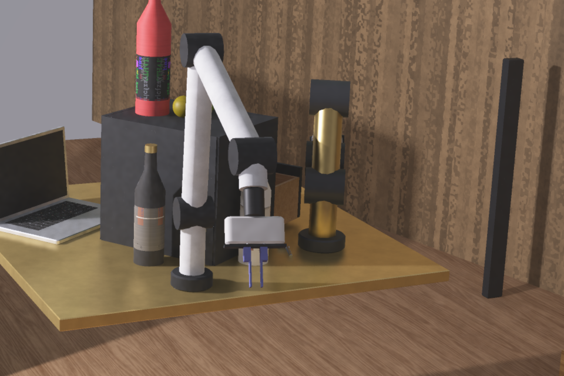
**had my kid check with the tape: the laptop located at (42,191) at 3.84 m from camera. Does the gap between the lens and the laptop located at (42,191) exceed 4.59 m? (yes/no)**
no

